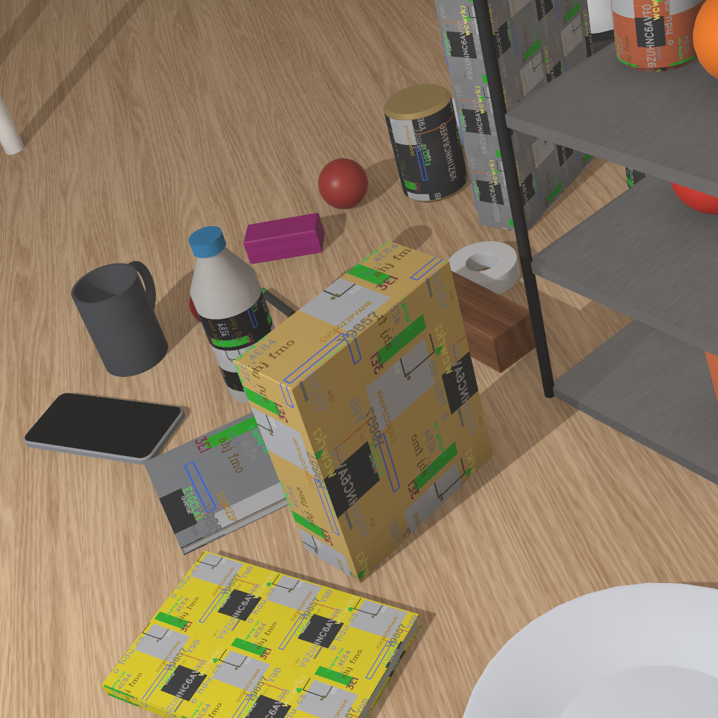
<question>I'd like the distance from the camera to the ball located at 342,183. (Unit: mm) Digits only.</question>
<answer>1294</answer>
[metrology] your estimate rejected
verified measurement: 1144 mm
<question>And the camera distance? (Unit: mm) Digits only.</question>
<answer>1144</answer>
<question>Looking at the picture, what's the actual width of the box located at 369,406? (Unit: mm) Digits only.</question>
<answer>157</answer>
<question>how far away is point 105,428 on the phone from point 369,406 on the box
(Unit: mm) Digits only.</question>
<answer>324</answer>
